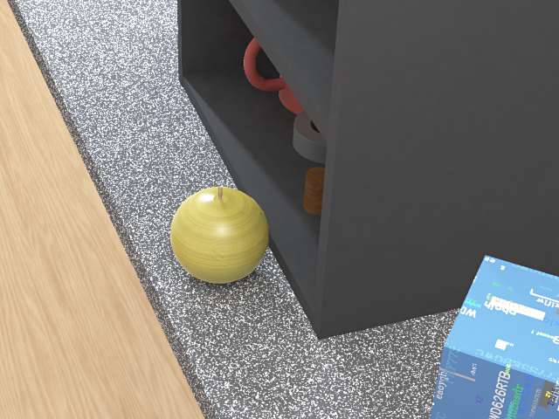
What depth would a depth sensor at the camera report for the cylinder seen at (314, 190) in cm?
approximately 79.4 cm
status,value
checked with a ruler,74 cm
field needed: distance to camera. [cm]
74 cm
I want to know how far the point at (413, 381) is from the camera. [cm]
approximately 64.4 cm
